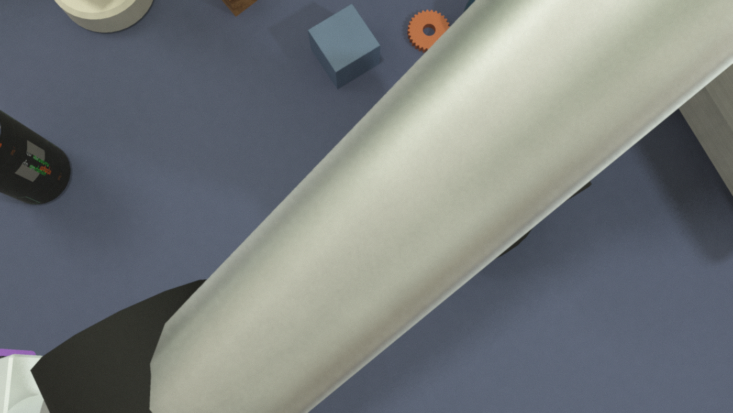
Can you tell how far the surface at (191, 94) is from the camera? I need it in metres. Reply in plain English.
That's 0.652 m.
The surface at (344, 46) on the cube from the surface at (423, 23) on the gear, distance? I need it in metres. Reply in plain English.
0.082 m
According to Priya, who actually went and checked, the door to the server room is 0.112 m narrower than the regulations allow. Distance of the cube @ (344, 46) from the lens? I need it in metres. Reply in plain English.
I'd estimate 0.615 m.
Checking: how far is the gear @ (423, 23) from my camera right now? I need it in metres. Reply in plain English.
Depth: 0.655 m.
